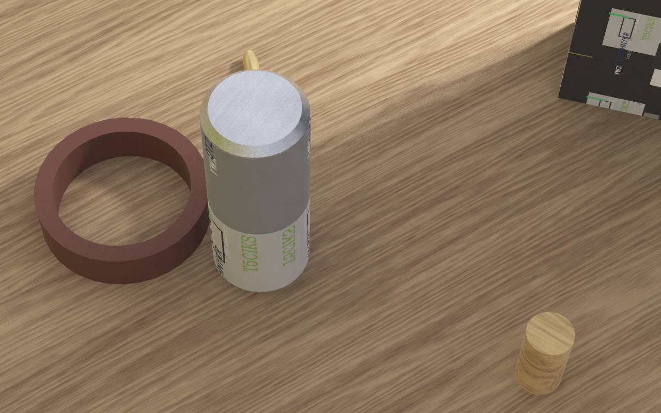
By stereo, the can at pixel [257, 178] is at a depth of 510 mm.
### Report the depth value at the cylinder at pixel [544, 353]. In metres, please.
0.531 metres.

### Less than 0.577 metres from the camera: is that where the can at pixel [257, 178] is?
Yep.

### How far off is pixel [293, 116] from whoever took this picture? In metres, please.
0.506 metres.

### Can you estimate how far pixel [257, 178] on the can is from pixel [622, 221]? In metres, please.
0.176 metres.

